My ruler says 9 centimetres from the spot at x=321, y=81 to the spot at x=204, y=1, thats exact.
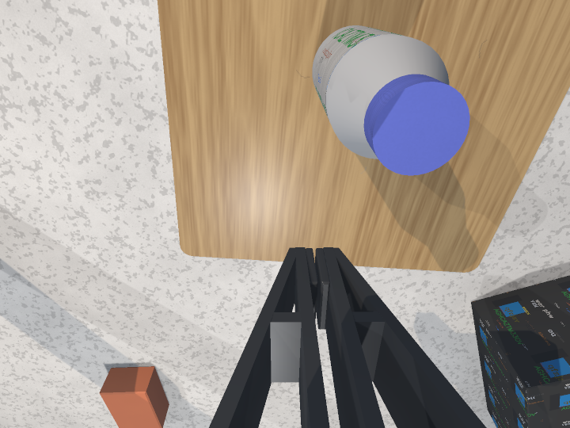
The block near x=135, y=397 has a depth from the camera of 35 centimetres.
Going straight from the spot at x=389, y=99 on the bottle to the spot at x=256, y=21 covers 13 centimetres.
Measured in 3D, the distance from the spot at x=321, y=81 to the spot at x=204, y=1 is 9 centimetres.
